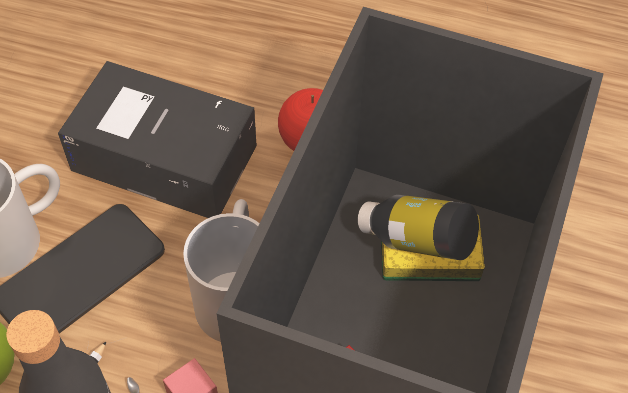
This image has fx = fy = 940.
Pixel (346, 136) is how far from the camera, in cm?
Pixel (346, 136) sits about 84.4 centimetres away.
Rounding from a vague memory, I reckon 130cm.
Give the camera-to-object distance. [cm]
Pixel (346, 136) sits about 84.4 centimetres away.
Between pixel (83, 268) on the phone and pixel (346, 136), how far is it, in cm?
Approximately 27.5 centimetres.
